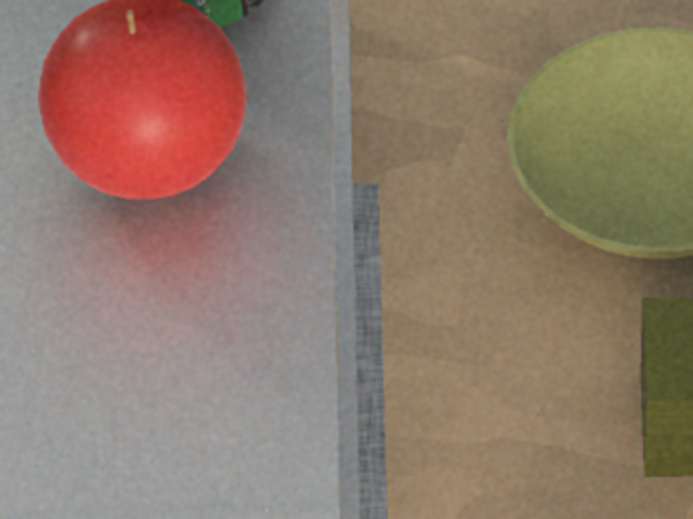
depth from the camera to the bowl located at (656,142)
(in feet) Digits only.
5.1
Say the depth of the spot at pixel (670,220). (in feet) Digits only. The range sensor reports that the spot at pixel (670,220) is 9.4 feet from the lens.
9.4
